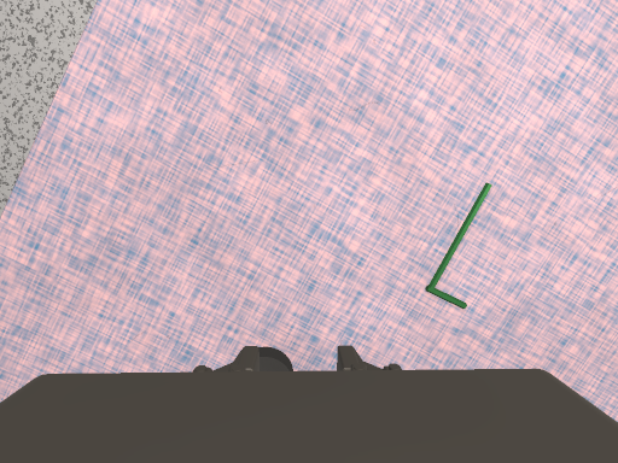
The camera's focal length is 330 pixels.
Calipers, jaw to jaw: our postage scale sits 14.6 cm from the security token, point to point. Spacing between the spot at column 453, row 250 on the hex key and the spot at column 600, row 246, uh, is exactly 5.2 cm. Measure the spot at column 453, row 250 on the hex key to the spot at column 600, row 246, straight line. 5.2 cm
